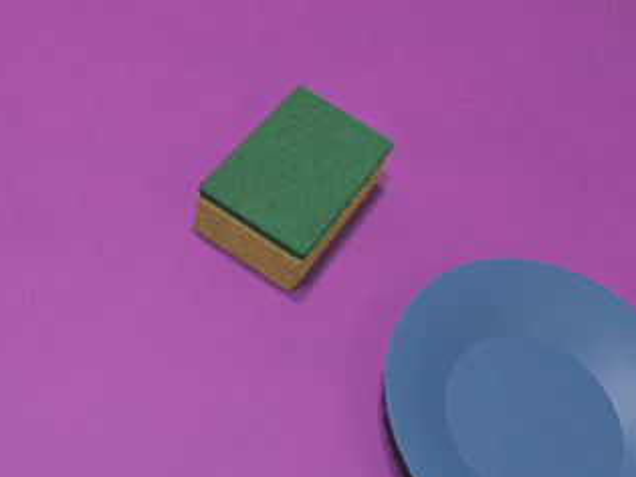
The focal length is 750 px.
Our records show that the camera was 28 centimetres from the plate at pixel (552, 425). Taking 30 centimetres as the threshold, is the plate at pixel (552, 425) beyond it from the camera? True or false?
False
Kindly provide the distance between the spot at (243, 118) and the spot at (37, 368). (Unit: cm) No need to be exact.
15
